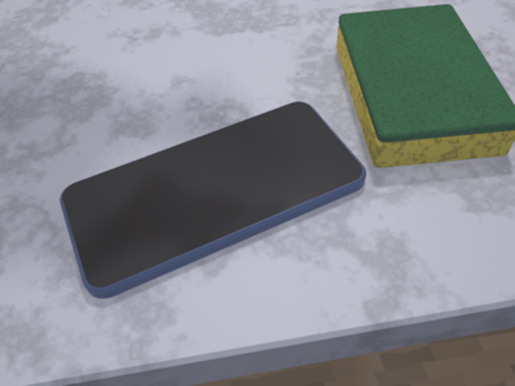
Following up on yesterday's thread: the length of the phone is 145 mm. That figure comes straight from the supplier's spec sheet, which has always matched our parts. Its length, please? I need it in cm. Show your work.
Physical size ≈ 14.5 cm (your figure)
No estimate is needed, so the answer is 14.5 cm.
